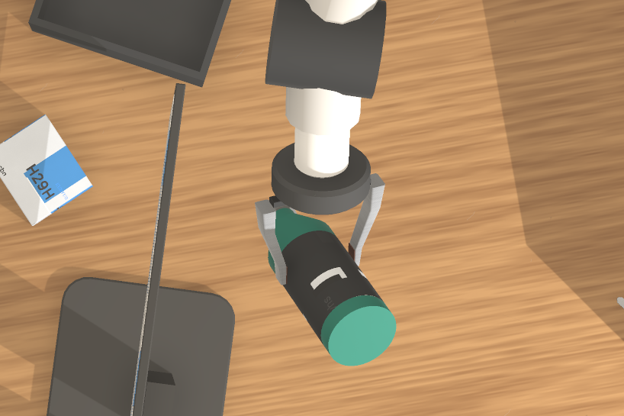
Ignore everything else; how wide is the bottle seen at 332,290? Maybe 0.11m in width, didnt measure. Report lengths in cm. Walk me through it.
Depth ~ 221.3 cm
Edges: (295, 303), (355, 261)
Size in pixels = sqrt((355 - 295)**2 + (303 - 261)**2) = 73 px
Focal length ~ 2640 px
Physical size = depth * size in pixels / focal length = 221.3 * 73 / 2640 = 6.1 cm
